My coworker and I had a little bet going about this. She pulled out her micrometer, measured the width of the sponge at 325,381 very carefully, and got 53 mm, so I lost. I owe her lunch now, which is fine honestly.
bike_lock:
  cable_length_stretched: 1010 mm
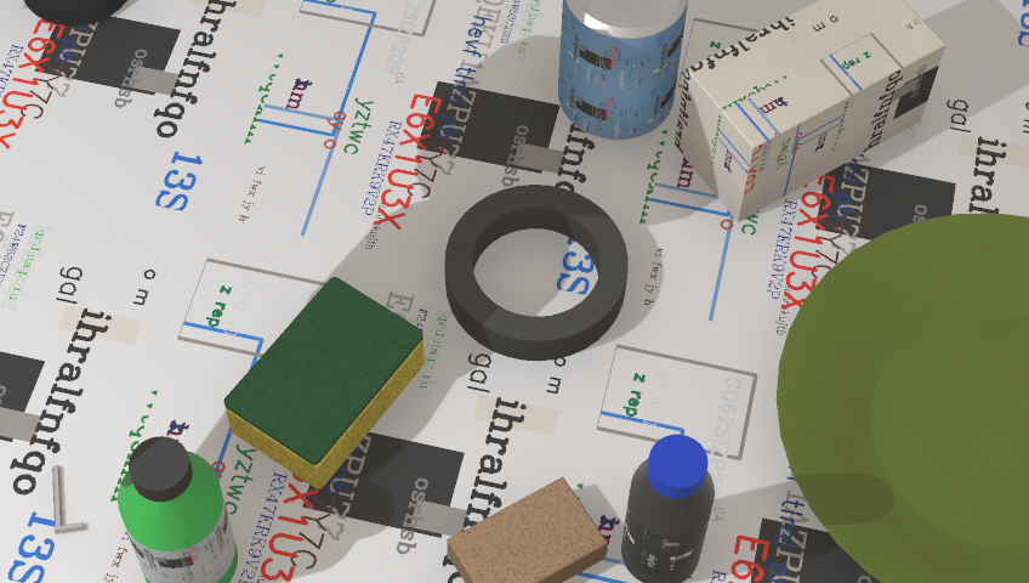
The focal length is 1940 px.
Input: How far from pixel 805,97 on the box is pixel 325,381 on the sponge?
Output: 237 mm
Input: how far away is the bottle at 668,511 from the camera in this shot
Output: 722 mm
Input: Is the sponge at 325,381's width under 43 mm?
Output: no
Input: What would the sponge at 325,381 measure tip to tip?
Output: 78 mm
